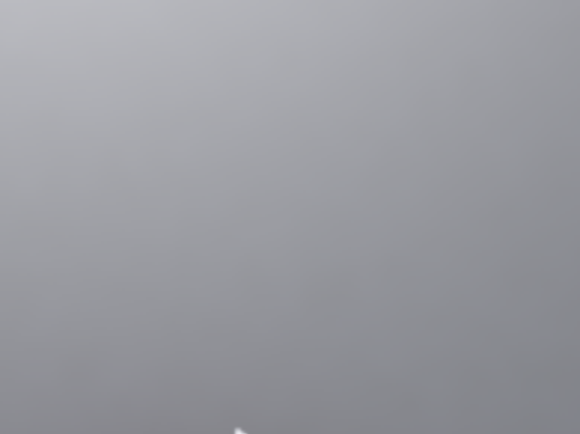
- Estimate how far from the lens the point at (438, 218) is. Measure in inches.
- 5.7 in
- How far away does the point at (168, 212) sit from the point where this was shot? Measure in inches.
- 5.5 in
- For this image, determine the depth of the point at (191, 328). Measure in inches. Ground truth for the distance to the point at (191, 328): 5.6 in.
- 5.6 in
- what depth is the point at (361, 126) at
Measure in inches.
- 5.6 in
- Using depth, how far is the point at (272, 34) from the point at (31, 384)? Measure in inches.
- 2.5 in
